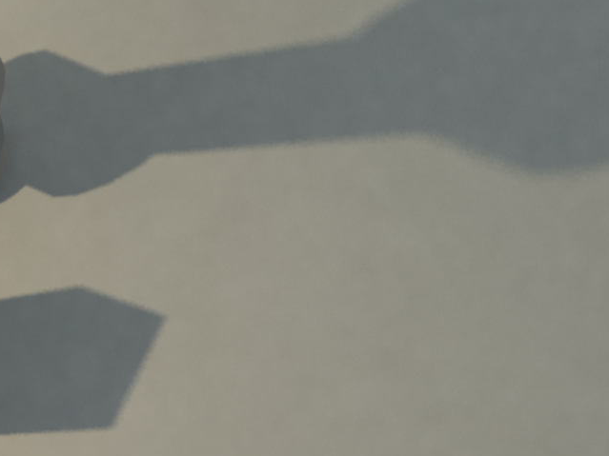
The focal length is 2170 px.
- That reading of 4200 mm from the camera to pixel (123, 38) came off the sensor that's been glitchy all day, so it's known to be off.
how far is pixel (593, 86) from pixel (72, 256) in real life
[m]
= 0.5
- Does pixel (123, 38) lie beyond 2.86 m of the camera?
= no
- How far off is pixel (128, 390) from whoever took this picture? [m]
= 1.78
